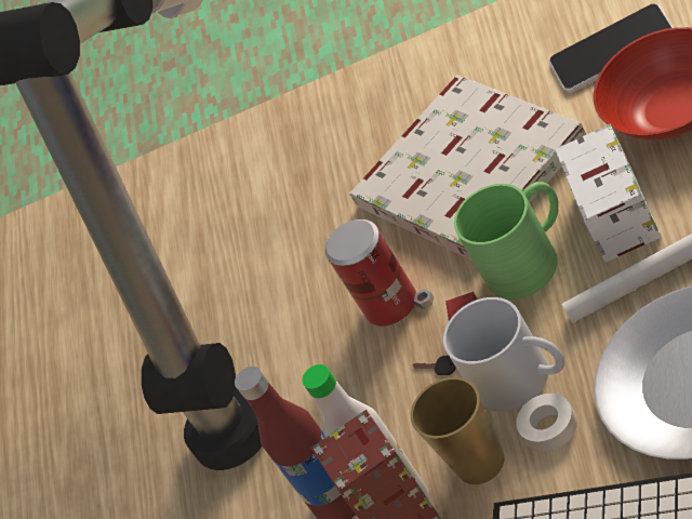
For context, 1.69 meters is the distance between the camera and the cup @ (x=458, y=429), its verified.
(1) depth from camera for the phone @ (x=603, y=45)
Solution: approximately 2 meters
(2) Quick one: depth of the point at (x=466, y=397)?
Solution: approximately 1.74 meters
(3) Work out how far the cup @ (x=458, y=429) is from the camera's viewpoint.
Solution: 1.69 meters
